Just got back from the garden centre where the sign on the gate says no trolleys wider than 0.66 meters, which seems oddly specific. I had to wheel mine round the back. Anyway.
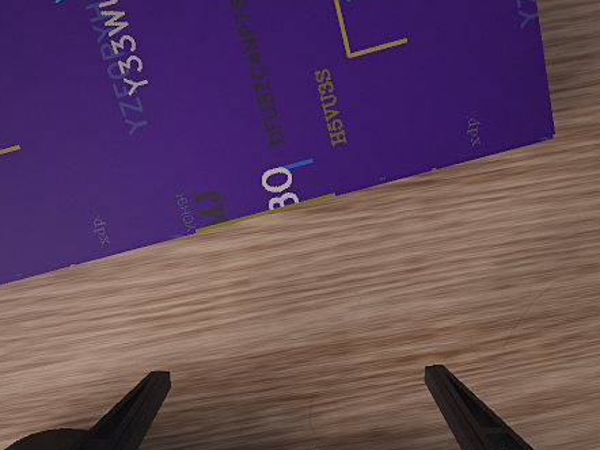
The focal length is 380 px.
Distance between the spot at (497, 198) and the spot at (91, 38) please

~0.124 meters.

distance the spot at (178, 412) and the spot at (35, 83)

~0.117 meters.

